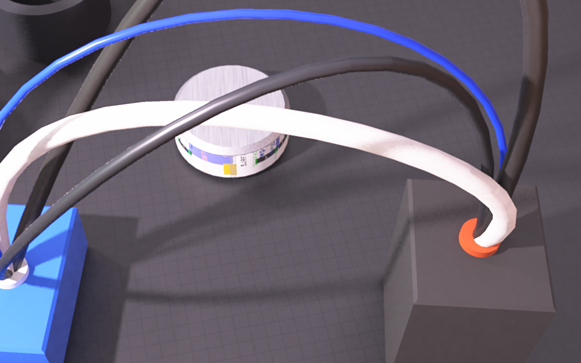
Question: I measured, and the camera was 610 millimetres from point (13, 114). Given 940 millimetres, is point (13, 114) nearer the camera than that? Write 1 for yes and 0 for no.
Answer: 1

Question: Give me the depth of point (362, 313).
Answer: The camera is 529 millimetres from point (362, 313).

